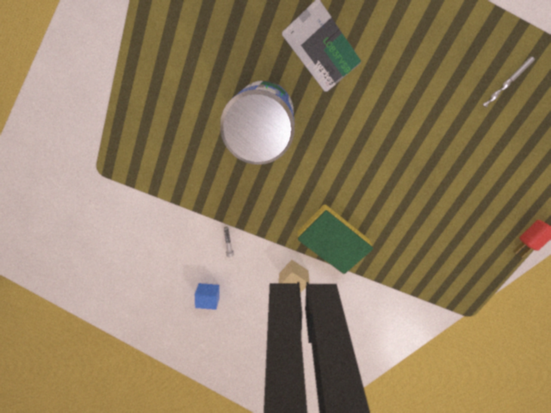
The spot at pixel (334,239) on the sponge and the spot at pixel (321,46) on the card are 25.1 centimeters apart.
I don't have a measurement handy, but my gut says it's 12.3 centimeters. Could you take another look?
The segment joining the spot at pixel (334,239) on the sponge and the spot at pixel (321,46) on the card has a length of 25.1 centimeters.
